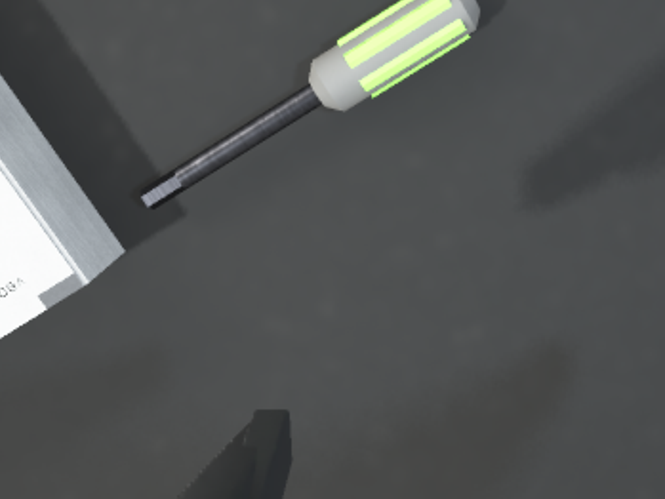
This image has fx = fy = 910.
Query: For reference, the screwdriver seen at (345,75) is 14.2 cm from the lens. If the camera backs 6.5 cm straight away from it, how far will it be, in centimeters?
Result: 20.7 cm
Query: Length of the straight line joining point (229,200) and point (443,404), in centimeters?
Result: 5.4 cm
